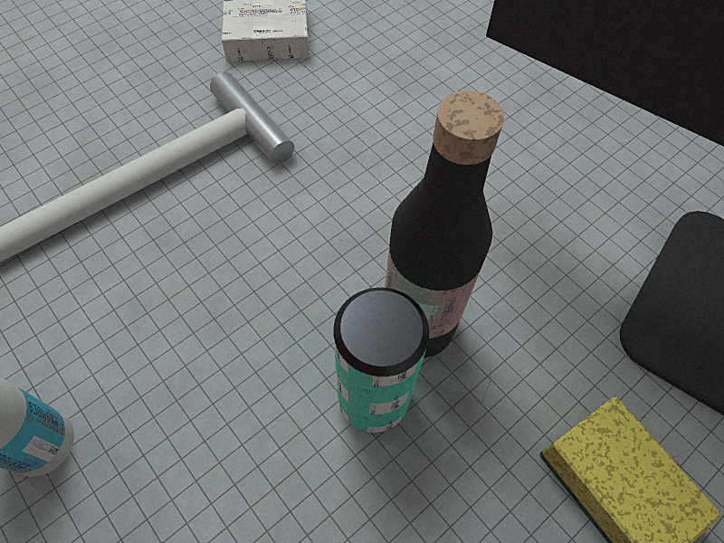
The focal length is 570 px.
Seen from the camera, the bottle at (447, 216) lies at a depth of 298mm.
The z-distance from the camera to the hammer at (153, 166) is 503mm.
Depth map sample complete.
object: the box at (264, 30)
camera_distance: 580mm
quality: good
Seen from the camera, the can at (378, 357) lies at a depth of 300mm.
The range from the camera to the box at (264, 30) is 580mm.
